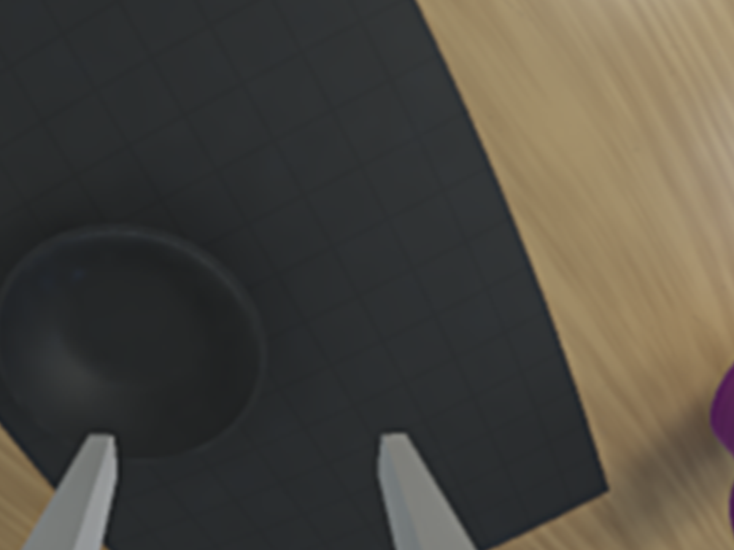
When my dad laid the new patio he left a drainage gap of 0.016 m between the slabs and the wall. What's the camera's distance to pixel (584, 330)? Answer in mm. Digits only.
339

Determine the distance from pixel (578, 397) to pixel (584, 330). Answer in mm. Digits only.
40

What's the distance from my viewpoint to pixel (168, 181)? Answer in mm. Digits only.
276

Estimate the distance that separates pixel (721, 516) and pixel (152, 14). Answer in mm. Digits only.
455

